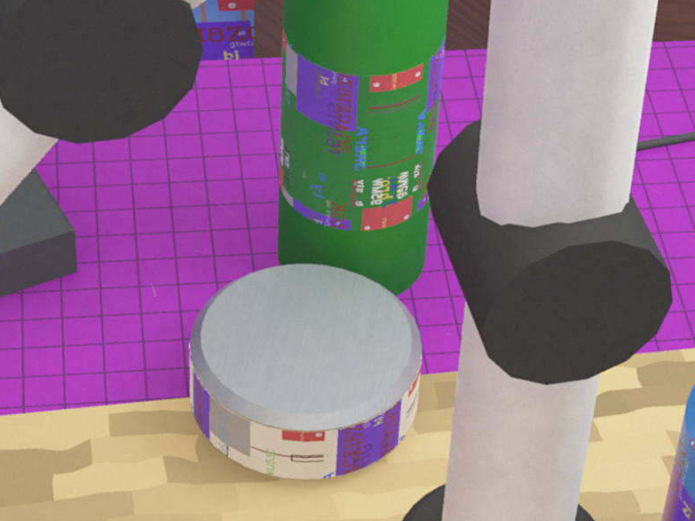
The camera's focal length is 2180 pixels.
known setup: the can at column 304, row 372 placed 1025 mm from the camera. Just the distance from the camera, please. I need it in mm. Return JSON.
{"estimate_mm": 1025}
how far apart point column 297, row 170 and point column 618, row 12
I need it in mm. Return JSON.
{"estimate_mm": 380}
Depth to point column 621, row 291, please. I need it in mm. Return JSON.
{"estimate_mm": 795}
